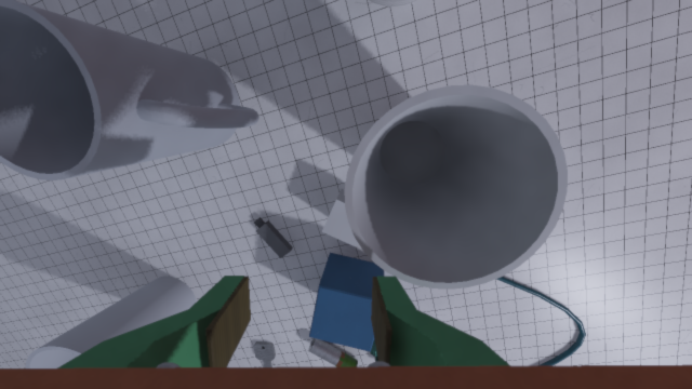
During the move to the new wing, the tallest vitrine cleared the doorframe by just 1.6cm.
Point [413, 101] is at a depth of 8.8cm.
